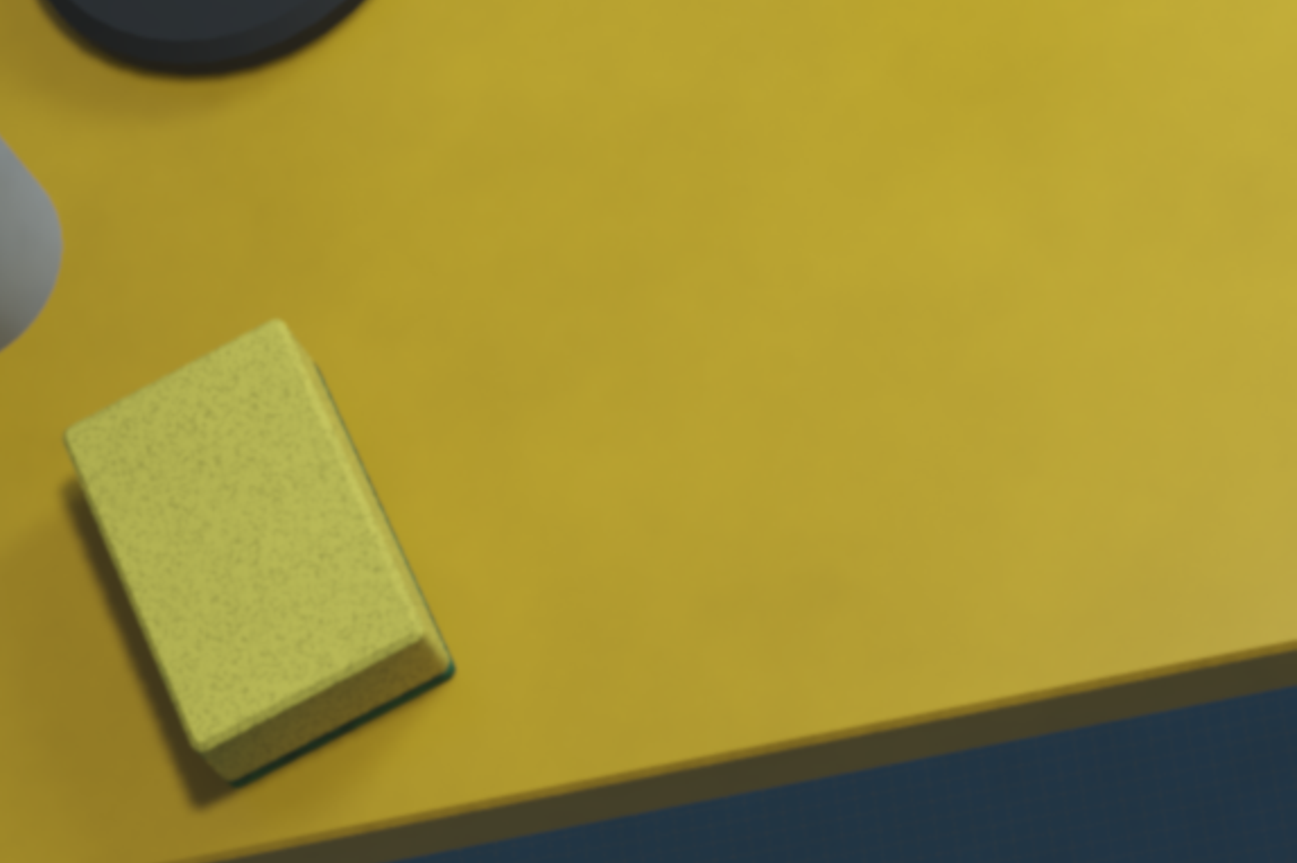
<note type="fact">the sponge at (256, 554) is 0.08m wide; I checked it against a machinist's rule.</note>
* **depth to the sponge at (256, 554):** 1.59m
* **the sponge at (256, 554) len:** 0.12m
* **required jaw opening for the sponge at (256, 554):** 0.08m
